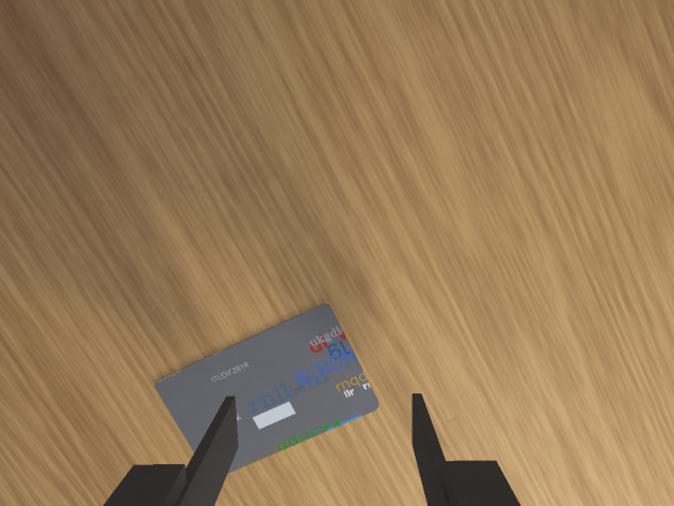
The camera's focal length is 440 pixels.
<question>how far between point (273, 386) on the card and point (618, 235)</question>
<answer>About 15.8 cm.</answer>
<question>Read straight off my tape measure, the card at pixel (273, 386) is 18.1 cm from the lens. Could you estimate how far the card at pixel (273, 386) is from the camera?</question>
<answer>18.1 cm.</answer>
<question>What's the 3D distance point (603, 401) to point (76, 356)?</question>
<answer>About 21.5 cm.</answer>
